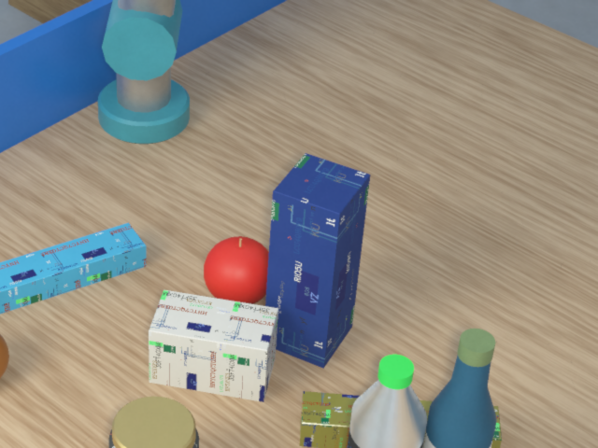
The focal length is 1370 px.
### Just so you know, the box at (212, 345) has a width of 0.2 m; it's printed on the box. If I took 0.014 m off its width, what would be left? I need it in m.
0.186 m.

